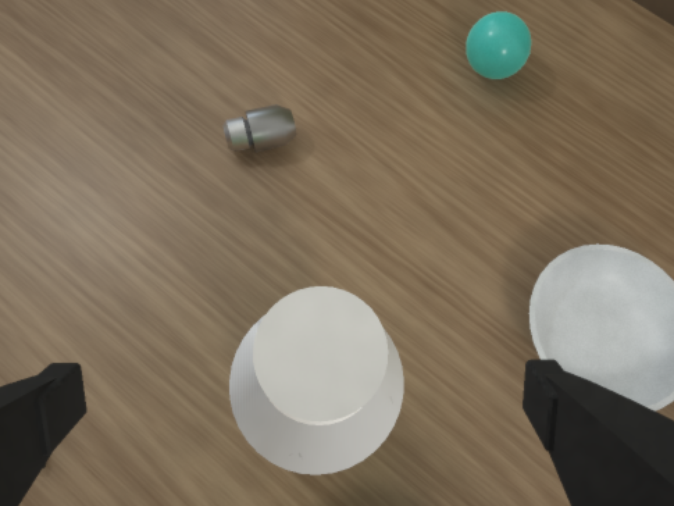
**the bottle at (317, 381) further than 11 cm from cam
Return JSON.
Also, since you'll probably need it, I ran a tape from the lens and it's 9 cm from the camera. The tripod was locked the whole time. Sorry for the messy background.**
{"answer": false}

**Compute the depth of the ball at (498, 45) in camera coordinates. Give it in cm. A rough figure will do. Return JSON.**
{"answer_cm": 23}

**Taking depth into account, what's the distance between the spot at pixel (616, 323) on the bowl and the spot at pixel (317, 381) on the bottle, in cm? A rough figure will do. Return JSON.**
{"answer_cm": 17}

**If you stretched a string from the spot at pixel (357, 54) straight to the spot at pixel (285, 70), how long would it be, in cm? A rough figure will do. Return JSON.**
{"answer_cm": 3}

